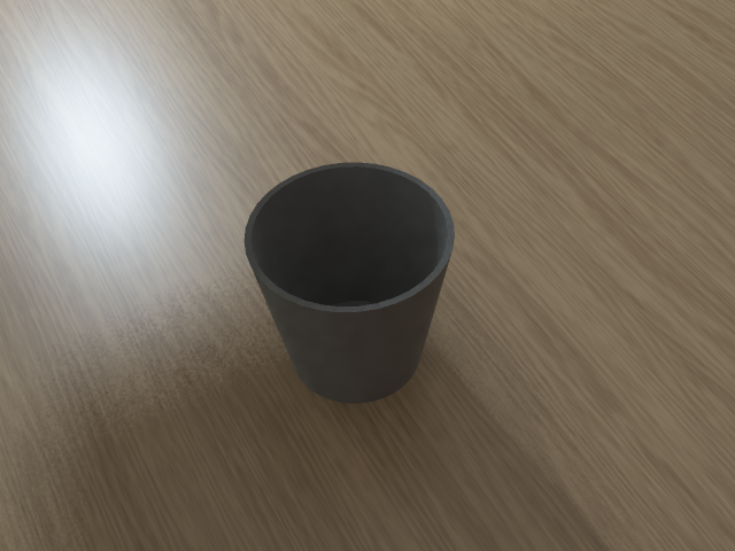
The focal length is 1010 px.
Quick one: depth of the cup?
The depth is 50 cm.
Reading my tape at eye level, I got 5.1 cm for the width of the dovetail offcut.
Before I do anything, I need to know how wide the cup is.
About 8.5 cm.
